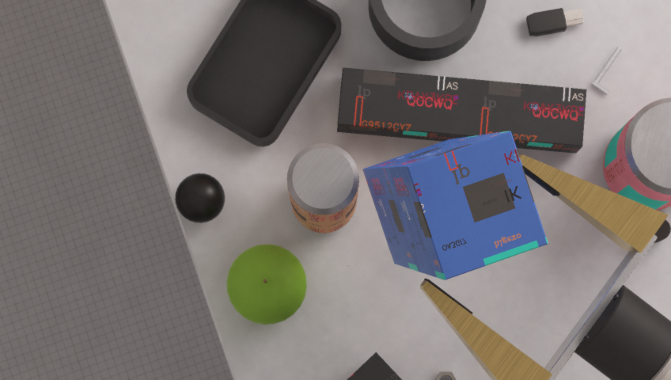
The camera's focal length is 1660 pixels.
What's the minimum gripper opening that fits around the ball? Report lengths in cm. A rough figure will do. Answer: About 4 cm.
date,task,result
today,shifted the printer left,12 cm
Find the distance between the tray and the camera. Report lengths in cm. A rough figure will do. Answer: About 135 cm.
